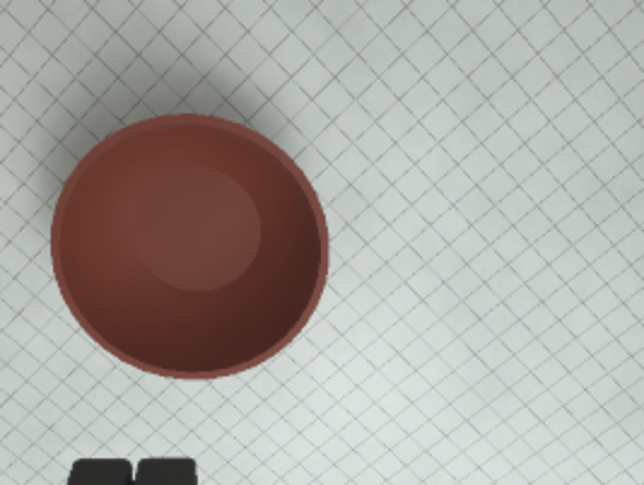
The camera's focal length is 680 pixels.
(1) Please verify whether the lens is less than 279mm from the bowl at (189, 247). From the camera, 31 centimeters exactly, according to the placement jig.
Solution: No
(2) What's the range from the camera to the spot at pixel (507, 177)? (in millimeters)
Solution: Approx. 320mm
